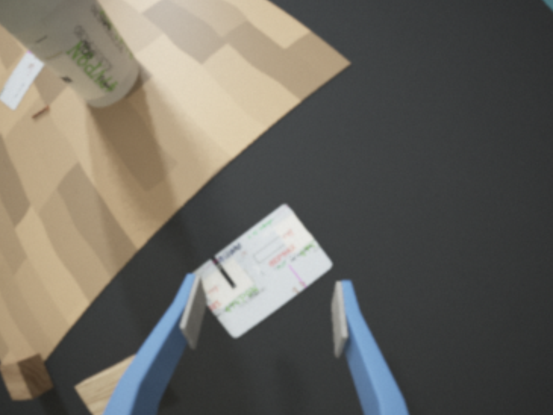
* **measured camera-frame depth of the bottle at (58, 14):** 0.111 m
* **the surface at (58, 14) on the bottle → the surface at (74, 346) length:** 0.24 m
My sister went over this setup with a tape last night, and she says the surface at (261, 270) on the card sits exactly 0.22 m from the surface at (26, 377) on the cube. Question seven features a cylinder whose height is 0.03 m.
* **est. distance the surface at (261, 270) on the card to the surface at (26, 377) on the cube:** 0.22 m
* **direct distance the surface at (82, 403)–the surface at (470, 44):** 0.502 m
